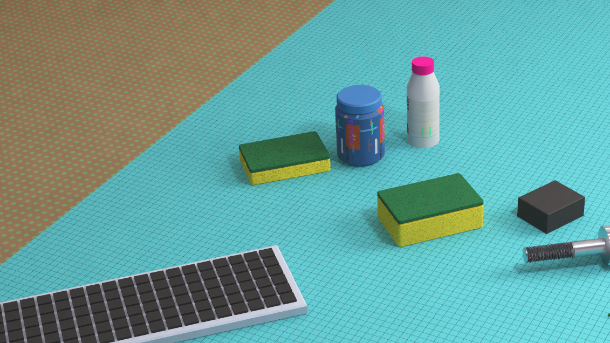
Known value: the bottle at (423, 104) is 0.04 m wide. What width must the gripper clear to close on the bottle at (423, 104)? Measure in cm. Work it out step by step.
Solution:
True size = 4.0 cm (from the question)
There's nothing to calculate: the width is 4.0 cm.
